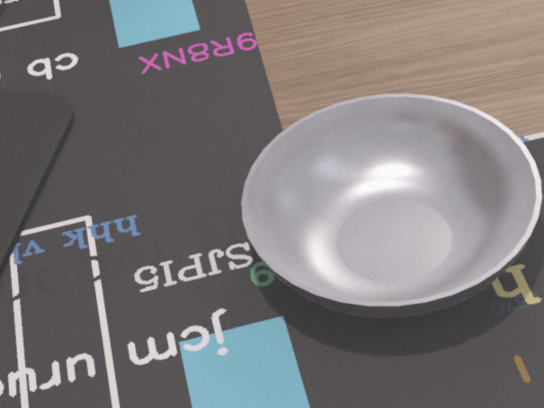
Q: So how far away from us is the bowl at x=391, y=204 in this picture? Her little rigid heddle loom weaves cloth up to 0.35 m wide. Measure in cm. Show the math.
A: True span ≈ 17.0 cm
Edge pixels: (242, 205), (539, 205)
Span in pixels = 539 − 242 = 297 px
Focal length ≈ 1200 px
Distance from the camera = focal length × true span / span in pixels = 1200 × 17.0 / 297 = 68.7 cm
